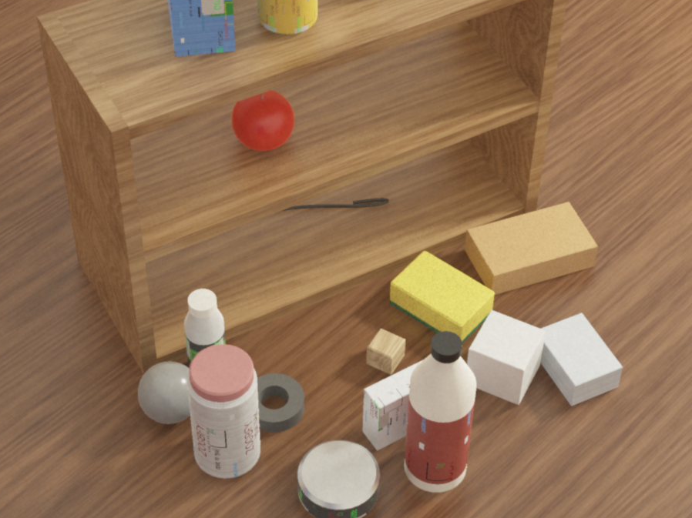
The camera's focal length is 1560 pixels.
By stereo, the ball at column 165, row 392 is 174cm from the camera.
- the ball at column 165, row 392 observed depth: 174cm
